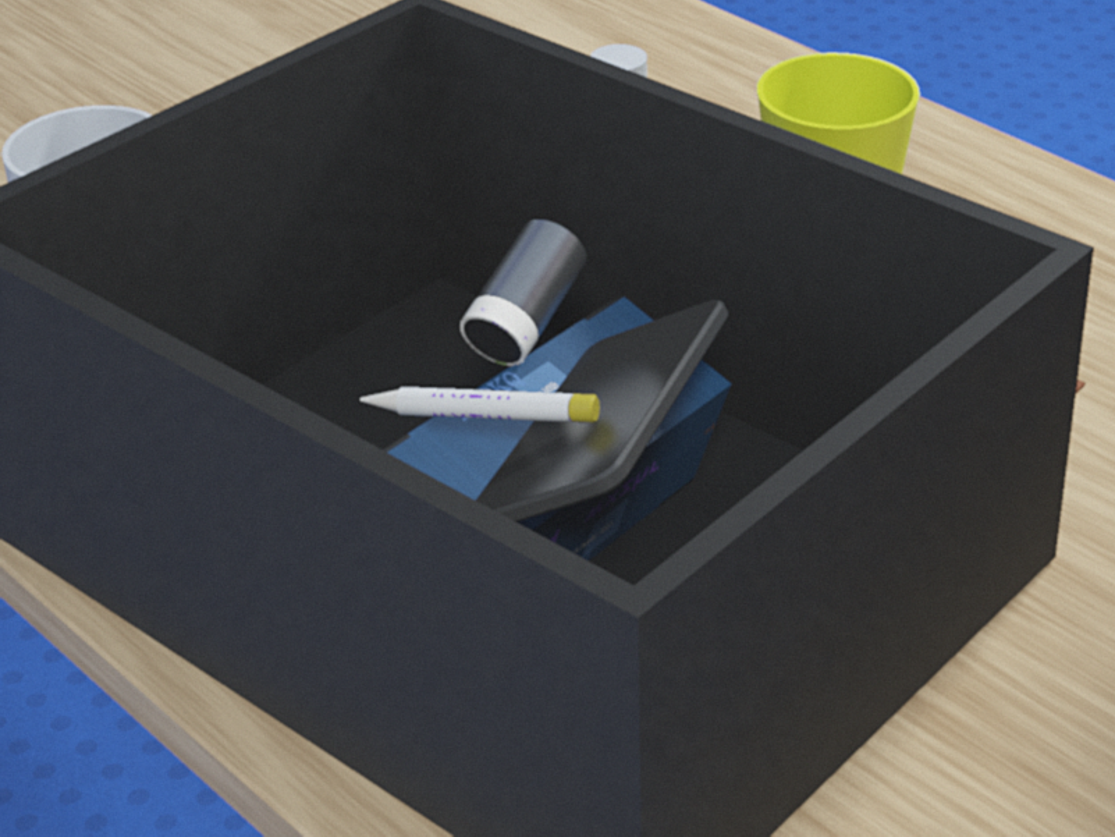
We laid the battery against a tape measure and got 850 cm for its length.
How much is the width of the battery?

3.2 cm

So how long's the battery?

About 6.8 cm, going by the photo. Is 850 cm a typo?

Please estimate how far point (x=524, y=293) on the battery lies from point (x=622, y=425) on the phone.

12.1 cm

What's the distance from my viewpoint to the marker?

88.8 cm

